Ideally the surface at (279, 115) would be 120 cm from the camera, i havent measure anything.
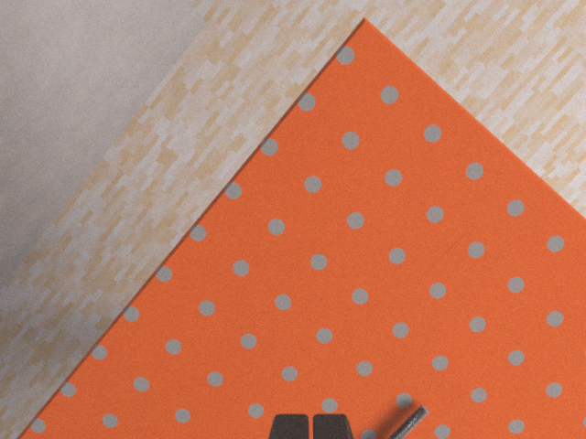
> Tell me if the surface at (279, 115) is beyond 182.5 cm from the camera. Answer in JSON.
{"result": false}
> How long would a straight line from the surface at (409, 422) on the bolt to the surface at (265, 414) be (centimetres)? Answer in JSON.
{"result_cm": 8.1}
